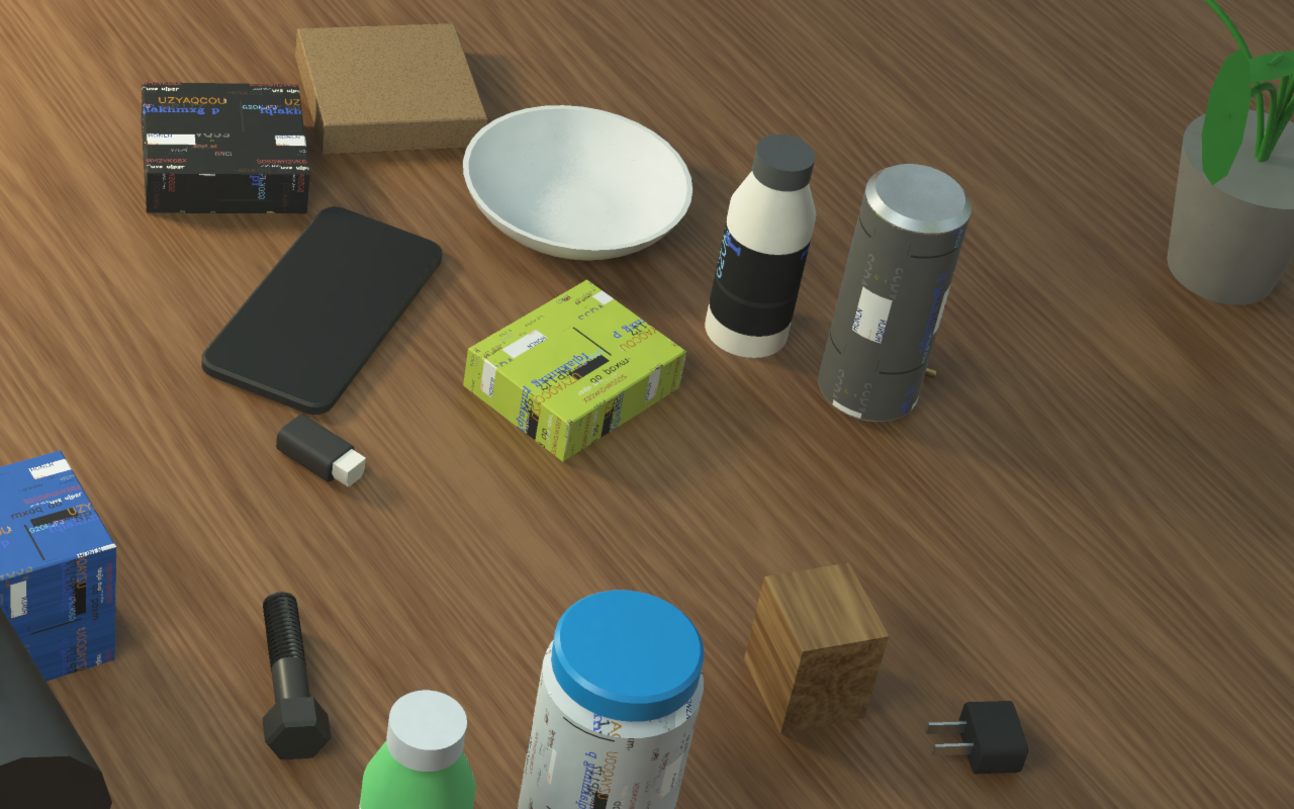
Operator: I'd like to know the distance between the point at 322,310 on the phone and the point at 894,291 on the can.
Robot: 29 cm.
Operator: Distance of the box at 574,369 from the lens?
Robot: 135 cm.
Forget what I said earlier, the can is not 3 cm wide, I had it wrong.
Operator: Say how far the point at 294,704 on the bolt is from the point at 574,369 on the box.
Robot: 26 cm.
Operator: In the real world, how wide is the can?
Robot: 5 cm.
